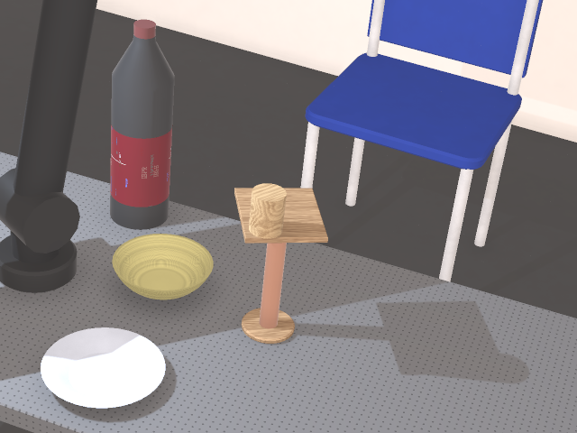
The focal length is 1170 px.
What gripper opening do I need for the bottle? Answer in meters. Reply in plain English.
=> Maybe 0.09 m.
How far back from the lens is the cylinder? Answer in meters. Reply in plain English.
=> 1.39 m or so.
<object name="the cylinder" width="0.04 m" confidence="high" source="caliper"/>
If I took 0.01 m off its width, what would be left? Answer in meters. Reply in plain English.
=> That comes to 0.03 m.
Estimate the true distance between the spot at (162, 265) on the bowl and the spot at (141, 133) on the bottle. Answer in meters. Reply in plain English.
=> It comes to 0.19 m.
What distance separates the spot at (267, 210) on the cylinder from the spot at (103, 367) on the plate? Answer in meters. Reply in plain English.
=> Straight line: 0.29 m.
